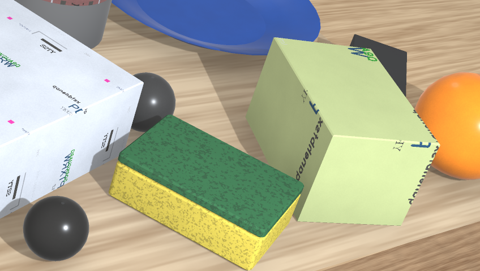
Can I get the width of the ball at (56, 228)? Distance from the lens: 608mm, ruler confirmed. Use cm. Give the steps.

Distance from the camera = 60.8 cm (as stated)
Edge pixels: (23, 228), (89, 228)
Span in pixels = 89 - 23 = 66 px
Focal length ≈ 1020 px
Physical span = distance from the camera · span in pixels / focal length = 60.8 · 66 / 1020 = 3.9 cm
